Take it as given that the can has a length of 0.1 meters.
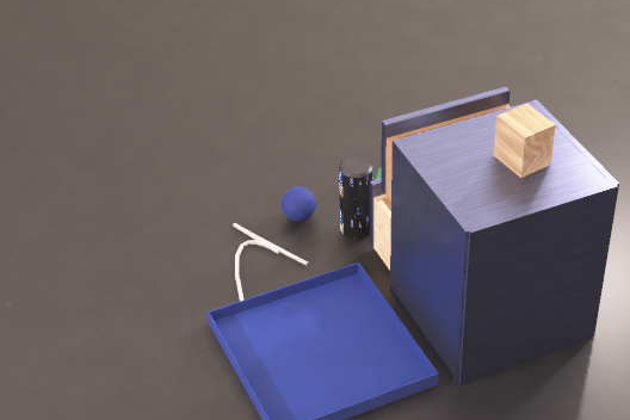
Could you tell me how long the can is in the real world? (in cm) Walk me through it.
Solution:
Actual size ≈ 10.0 cm (from the question)
So the length is 10.0 cm.
